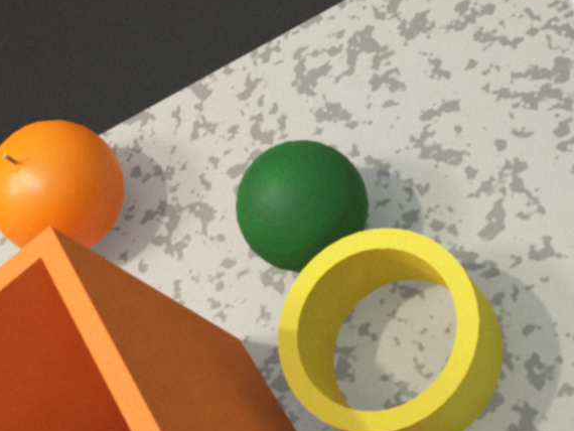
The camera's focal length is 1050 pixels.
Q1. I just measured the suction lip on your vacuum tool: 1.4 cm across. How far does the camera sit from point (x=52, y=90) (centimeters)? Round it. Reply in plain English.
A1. Roughly 153 cm from the viewpoint.

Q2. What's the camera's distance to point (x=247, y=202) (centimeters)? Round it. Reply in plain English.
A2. Depth: 51 cm.

